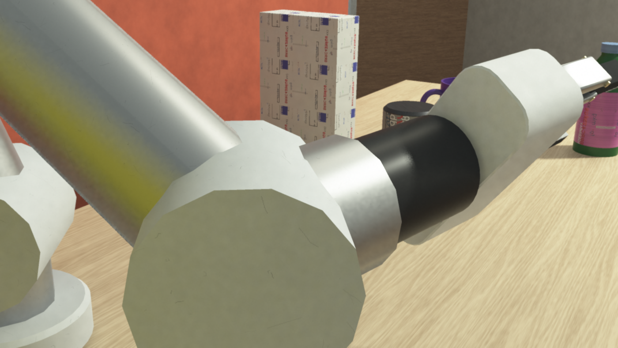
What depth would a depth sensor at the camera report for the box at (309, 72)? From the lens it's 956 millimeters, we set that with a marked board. 956 millimeters
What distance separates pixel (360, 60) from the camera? 4396 millimeters
